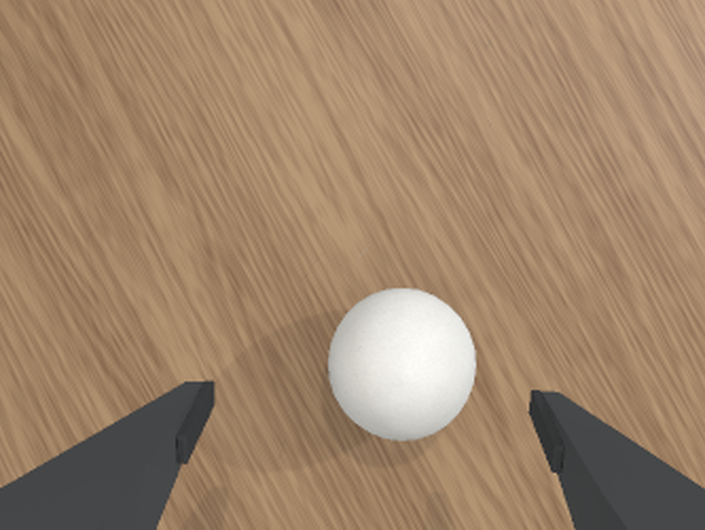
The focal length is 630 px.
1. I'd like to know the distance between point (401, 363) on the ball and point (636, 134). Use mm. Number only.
127
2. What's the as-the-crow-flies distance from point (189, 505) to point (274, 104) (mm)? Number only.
146
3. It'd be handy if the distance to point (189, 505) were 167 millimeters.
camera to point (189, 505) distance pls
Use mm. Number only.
235
